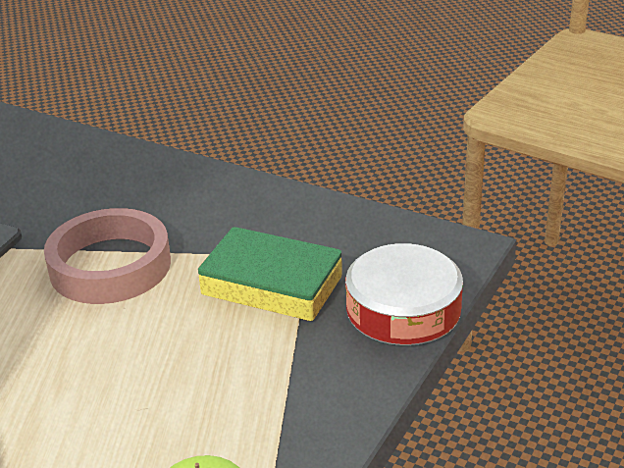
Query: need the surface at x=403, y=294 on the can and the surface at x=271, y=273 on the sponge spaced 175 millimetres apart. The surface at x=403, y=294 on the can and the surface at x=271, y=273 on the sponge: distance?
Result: The distance is about 104 millimetres.
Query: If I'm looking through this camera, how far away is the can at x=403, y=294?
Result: The camera is 722 millimetres from the can at x=403, y=294.
